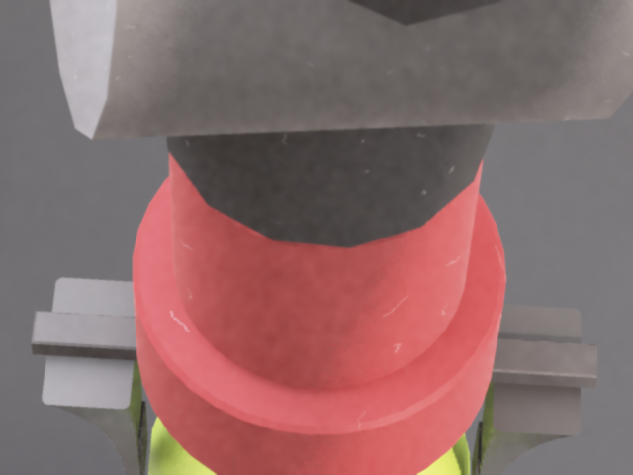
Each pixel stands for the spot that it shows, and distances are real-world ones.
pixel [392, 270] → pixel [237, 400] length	5.7 cm.
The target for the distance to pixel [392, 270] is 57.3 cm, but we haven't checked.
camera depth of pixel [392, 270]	54.4 cm.
